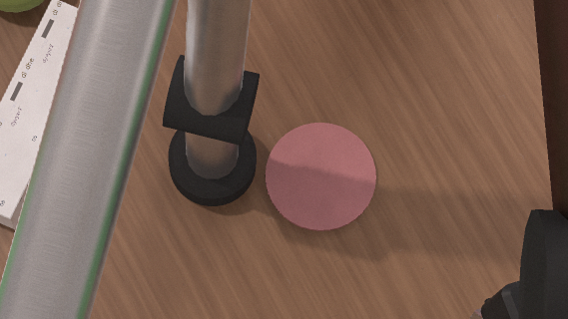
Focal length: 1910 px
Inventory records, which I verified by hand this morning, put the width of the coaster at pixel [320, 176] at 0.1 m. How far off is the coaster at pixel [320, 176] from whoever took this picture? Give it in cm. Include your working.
Real size ≈ 10.0 cm (given)
Edges: (266, 176), (375, 176)
Size in the image = 375 − 266 = 109 px
Distance = focal length × real size ÷ size in the image = 1910 × 10.0 ÷ 109 = 175.2 cm
